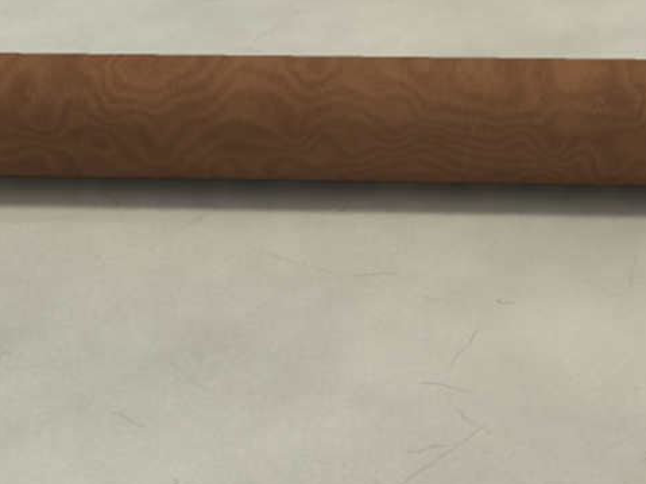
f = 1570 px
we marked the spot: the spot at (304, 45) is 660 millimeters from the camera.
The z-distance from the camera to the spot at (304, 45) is 660 millimeters.
